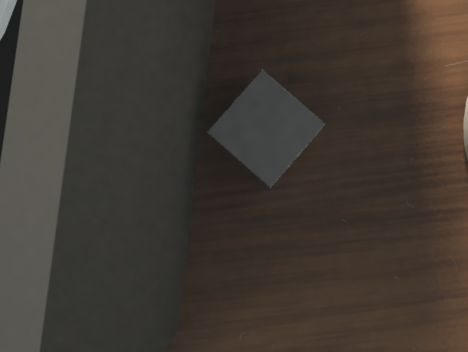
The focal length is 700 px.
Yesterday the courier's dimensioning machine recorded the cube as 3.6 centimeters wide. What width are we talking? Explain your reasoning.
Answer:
True size: about 3.6 cm (given)
No estimate is needed, so the answer is 3.6 cm.
